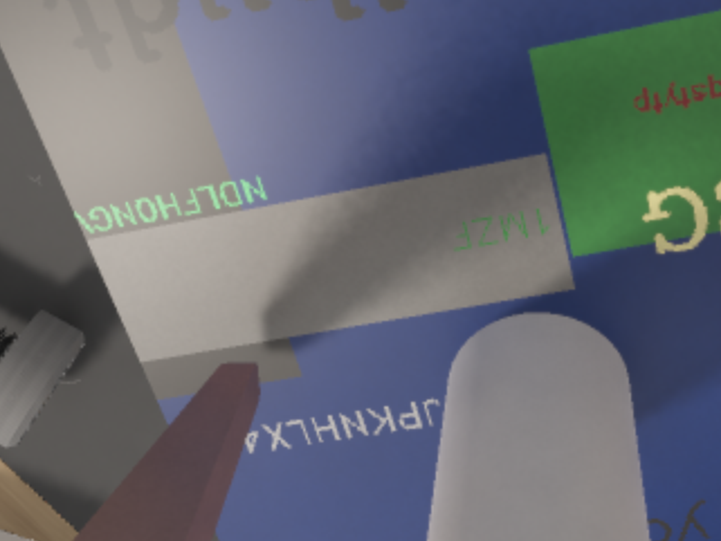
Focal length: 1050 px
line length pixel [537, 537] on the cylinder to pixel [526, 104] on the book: 5.9 cm
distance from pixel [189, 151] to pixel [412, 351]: 4.6 cm
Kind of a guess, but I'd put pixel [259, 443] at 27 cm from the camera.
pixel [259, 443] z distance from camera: 18.1 cm
